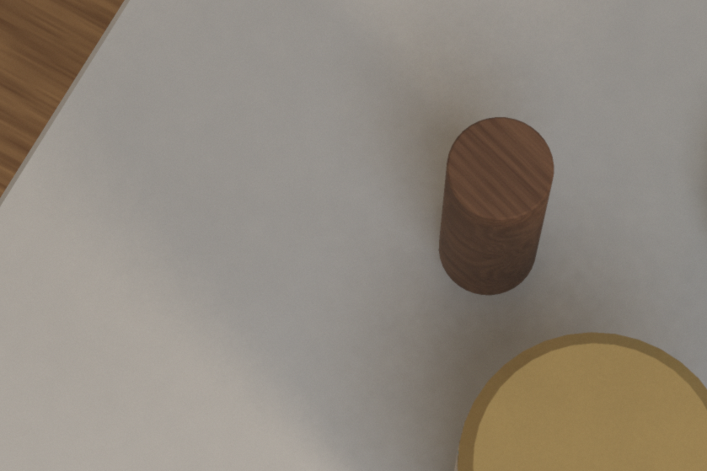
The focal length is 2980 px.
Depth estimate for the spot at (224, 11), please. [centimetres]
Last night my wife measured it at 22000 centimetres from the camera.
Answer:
That 22000 centimetres doesn't fit this picture. I'd estimate 93.9 centimetres.
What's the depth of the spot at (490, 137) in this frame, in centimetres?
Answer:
Around 83.6 centimetres
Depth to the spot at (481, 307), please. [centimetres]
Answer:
Around 91.3 centimetres
